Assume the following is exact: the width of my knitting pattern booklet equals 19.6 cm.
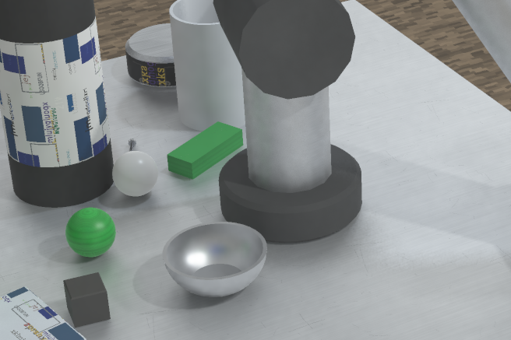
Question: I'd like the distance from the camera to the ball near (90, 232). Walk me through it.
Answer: Physical span ≈ 3.9 cm
Edges: (65, 232), (115, 232)
Span in the image = 115 - 65 = 50 px
Focal length ≈ 1450 px
Depth = focal length × physical span / span in the image = 1450 × 3.9 / 50 = 113.1 cm
